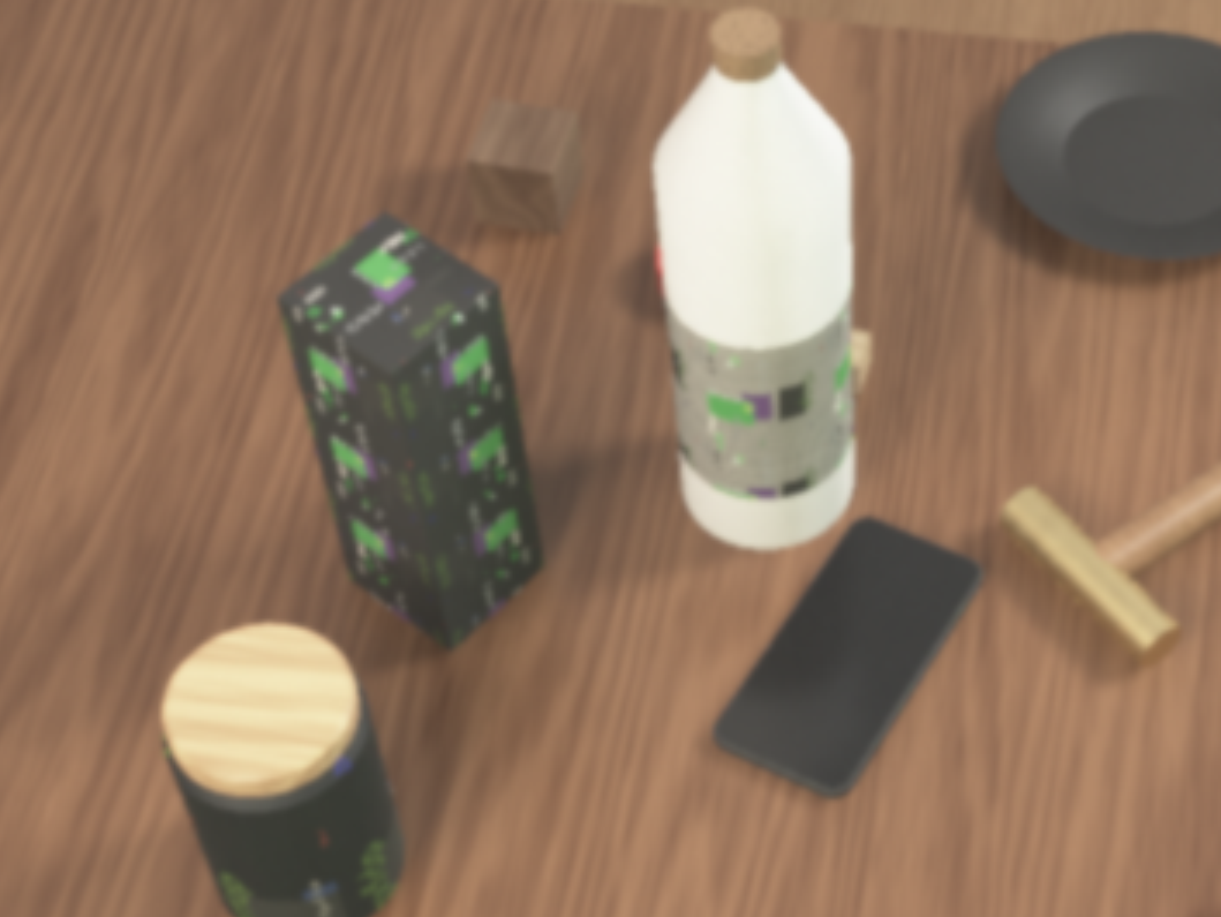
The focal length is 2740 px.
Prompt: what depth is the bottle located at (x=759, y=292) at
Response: About 1.244 m

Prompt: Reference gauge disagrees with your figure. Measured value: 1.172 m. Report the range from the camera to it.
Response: 1.172 m

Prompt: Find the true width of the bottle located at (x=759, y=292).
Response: About 0.079 m

